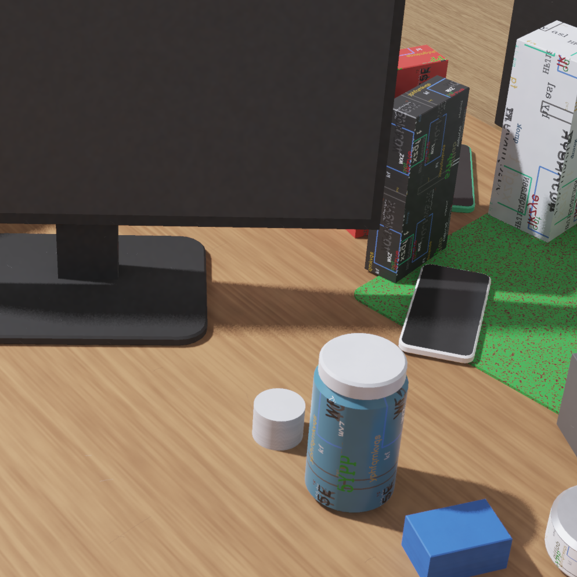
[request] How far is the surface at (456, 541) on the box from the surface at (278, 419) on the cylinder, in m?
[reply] About 0.182 meters apart.
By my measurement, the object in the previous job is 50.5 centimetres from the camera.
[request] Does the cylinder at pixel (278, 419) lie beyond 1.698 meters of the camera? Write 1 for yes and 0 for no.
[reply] 0
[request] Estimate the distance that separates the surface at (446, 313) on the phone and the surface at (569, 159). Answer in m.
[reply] Straight line: 0.215 meters.
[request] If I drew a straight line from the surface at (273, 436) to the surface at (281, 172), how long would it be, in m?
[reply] Estimated: 0.248 meters.
